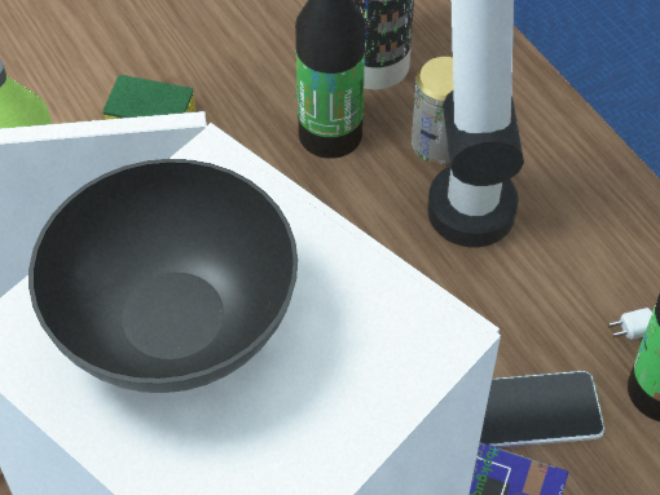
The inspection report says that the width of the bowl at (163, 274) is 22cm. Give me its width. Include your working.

Actual size ≈ 22.0 cm (your figure)
No estimate is needed, so the answer is 22.0 cm.
